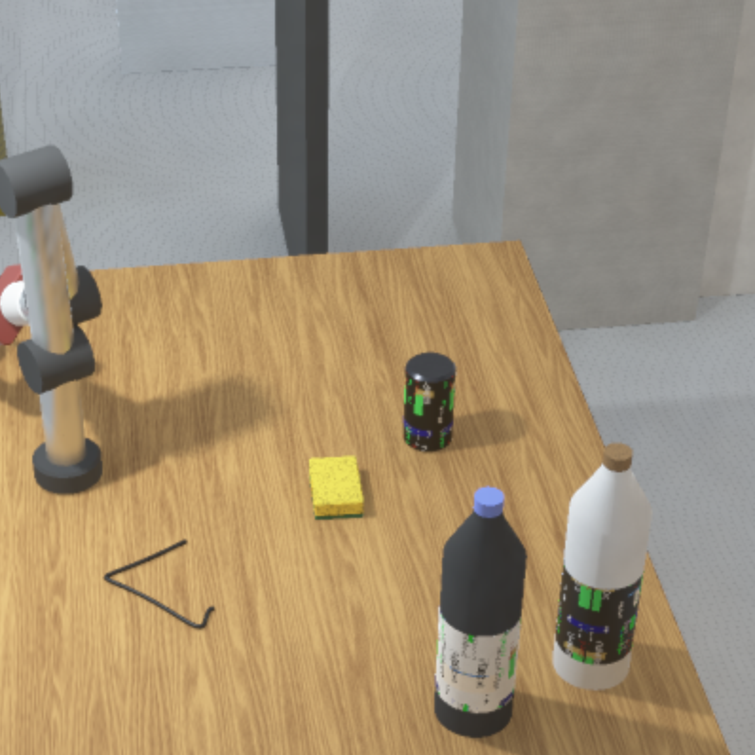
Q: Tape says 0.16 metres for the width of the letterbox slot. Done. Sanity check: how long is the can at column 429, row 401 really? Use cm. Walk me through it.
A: Distance ≈ 237.5 cm
Endpoints: (427, 450), (430, 354)
Span in pixels = √((430 − 427)² + (450 − 354)²) = 96 px
Focal length ≈ 1810 px
True span = distance × span in pixels ÷ focal length = 237.5 × 96 ÷ 1810 = 12.6 cm
